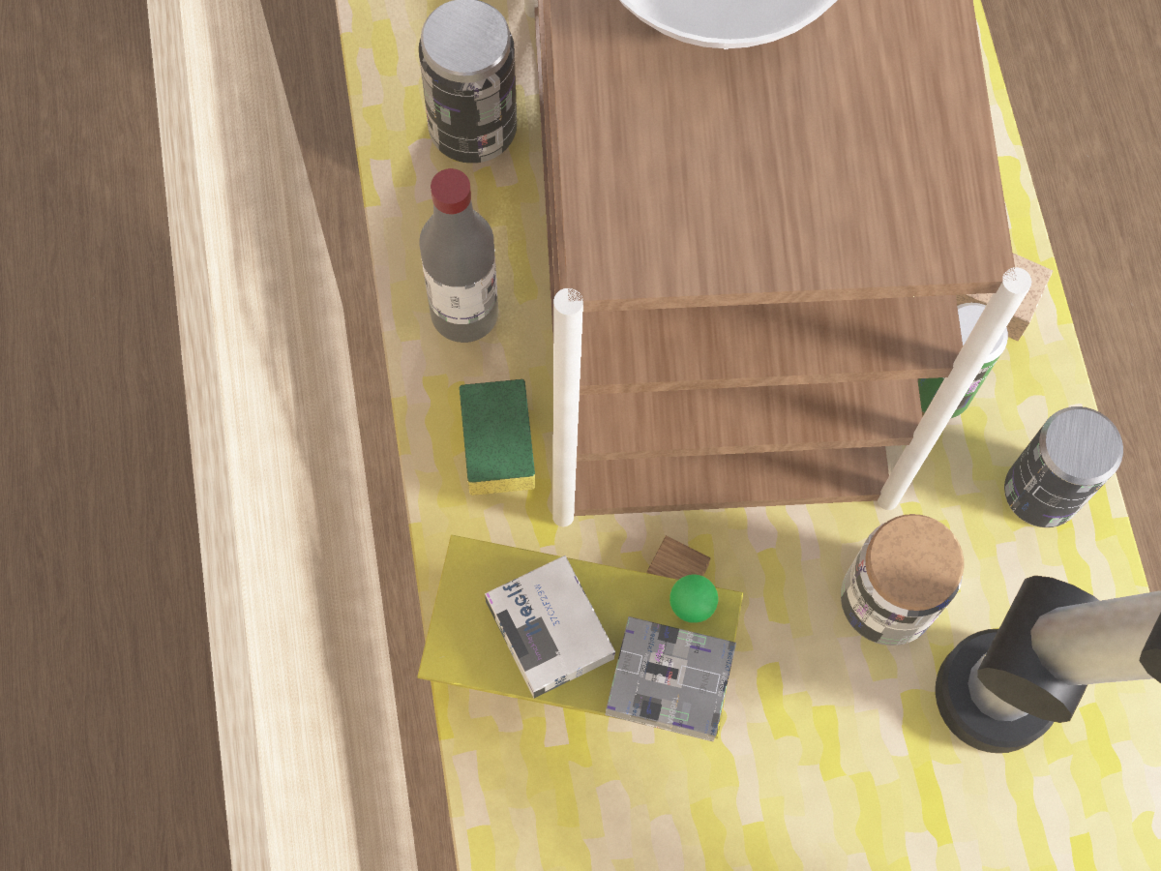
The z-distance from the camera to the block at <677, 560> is 1.44 m.
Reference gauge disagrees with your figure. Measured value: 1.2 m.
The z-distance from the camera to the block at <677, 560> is 1.2 m.
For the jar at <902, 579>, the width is 0.07 m.
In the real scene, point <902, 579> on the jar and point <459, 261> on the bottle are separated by 0.35 m, point to point.
